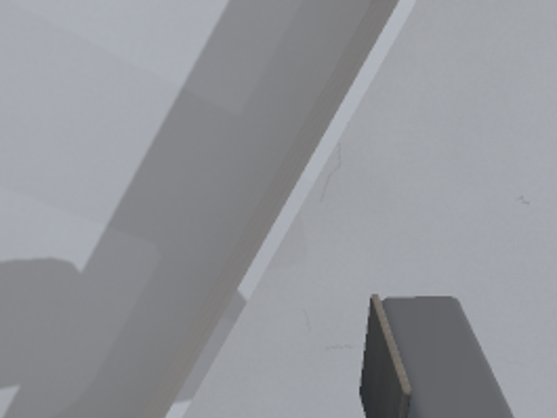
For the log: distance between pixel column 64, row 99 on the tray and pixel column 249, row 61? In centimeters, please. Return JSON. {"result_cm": 3.4}
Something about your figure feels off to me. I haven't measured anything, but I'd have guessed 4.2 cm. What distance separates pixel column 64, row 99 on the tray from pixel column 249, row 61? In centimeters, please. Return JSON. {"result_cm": 3.4}
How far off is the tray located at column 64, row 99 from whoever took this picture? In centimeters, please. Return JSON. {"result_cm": 16.4}
